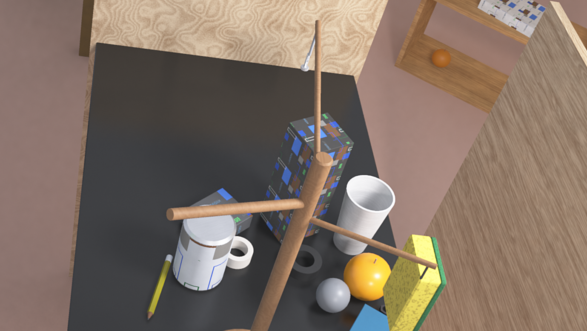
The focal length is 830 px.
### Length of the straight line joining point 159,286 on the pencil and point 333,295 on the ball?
About 24.7 centimeters apart.

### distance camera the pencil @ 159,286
That's 116.6 centimeters.

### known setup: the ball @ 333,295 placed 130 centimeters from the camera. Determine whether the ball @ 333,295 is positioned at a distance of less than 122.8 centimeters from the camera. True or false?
False

